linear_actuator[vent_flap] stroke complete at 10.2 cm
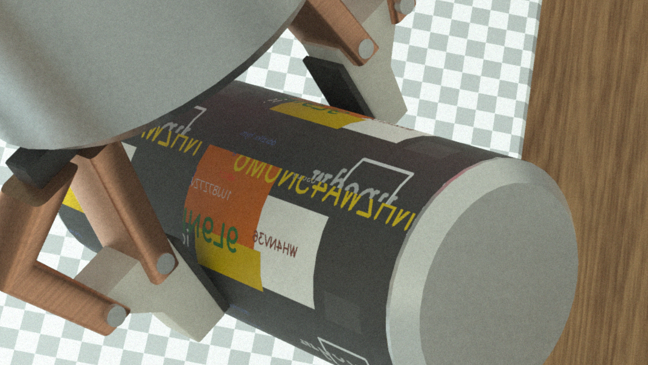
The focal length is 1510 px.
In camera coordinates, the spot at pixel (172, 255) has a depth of 31.6 cm.
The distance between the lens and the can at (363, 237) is 29.1 cm.
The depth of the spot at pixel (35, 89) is 27.5 cm.
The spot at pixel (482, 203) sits 28.8 cm from the camera.
